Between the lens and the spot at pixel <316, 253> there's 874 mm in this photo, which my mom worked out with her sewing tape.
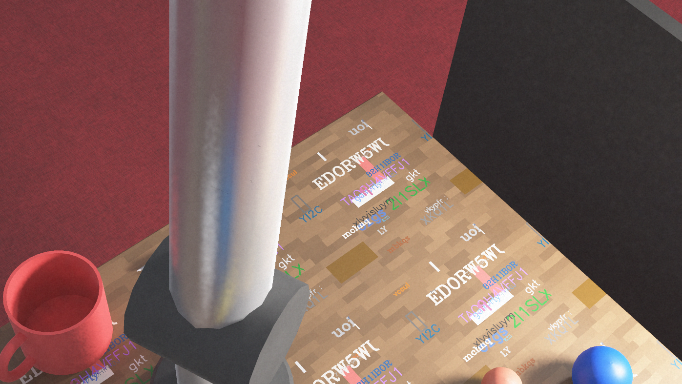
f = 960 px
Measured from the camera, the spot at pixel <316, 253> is 874 mm away.
